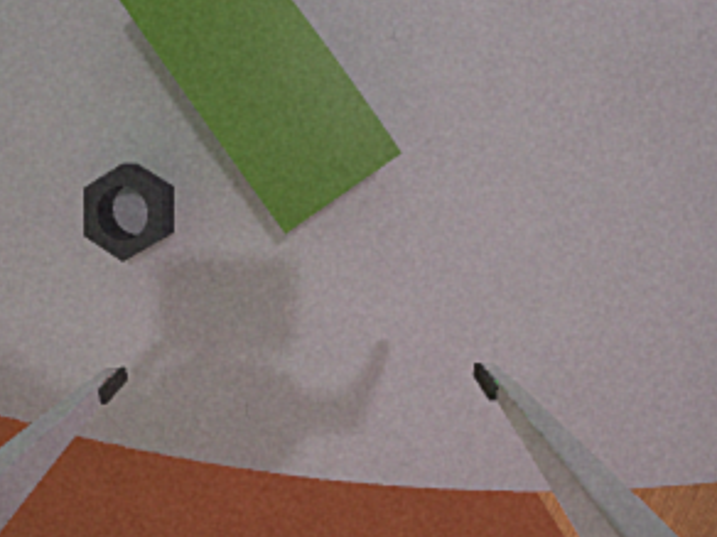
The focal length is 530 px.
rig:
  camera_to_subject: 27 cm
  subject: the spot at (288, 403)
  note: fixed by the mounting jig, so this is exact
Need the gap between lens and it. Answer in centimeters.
The camera is 27cm from the spot at (288, 403).
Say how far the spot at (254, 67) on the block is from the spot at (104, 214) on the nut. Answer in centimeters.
Straight line: 10.4cm.
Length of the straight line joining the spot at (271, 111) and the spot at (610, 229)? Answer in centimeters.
I get 18.8cm.
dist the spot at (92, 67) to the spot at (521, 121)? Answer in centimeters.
Straight line: 21.7cm.
